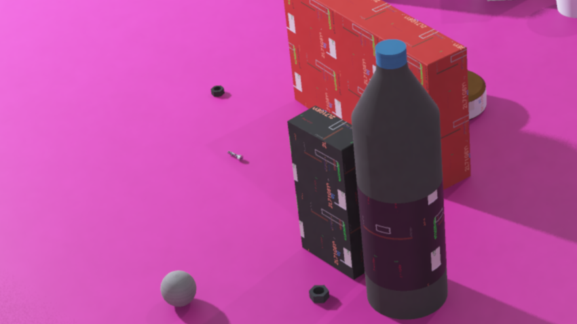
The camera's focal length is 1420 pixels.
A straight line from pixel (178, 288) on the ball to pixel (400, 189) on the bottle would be 0.9 ft long.
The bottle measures 0.3 ft across.
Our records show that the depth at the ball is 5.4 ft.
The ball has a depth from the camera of 5.4 ft.
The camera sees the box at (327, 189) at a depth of 5.3 ft.
